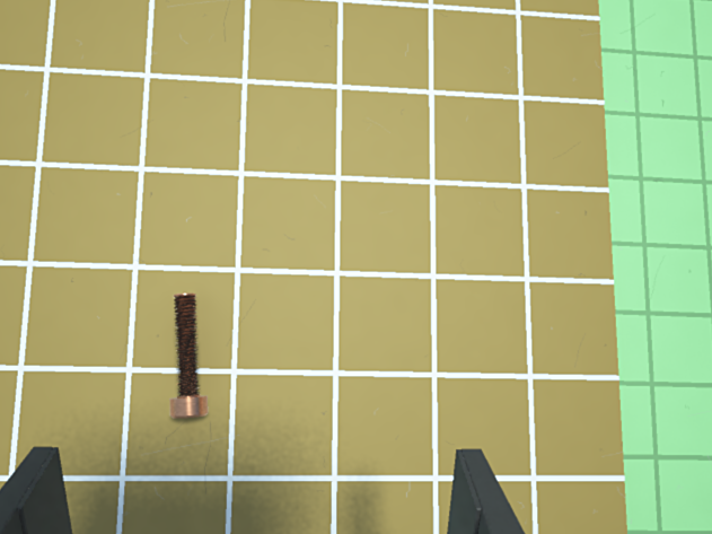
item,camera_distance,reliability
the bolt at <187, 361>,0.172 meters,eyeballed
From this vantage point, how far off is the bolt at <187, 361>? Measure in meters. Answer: I'd say 0.204 m.
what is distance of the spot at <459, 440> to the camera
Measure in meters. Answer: 0.224 m.
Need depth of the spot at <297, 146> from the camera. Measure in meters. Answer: 0.231 m or so.
